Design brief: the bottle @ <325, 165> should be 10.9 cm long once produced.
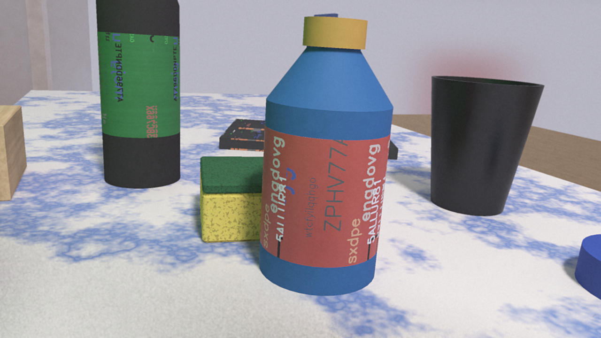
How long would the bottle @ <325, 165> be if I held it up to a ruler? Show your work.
Distance ≈ 21.6 cm
Edge pixels: (320, 295), (333, 17)
Span in the image = √((333 - 320)² + (295 - 17)²) = 278 px
Focal length ≈ 470 px
Real span = distance · span in the image / focal length = 21.6 · 278 / 470 = 12.8 cm
